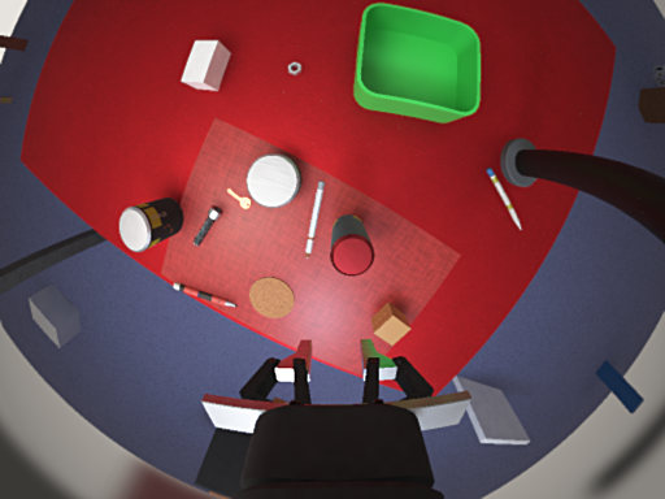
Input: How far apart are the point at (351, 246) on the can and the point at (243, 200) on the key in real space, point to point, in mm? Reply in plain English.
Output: About 221 millimetres apart.
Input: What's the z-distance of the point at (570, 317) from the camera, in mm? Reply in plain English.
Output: Around 1256 millimetres.
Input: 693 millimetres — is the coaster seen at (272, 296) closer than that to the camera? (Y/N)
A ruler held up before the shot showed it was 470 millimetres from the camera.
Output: Y
